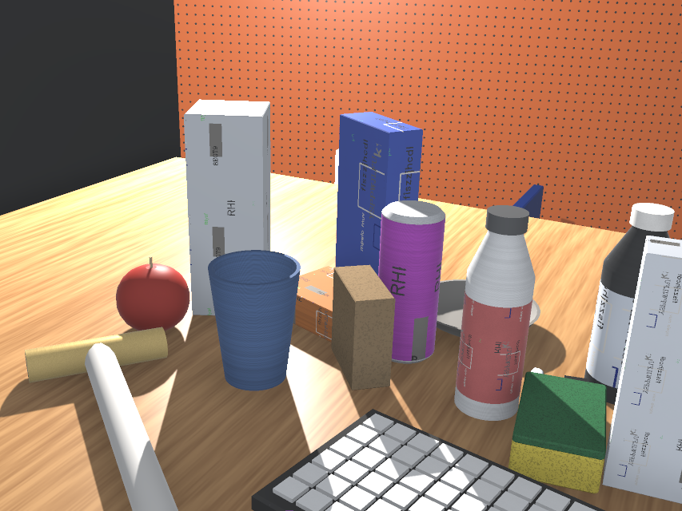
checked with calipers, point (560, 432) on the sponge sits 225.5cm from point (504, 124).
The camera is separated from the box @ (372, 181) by 69cm.
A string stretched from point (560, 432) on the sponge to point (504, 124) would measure 225.5cm.
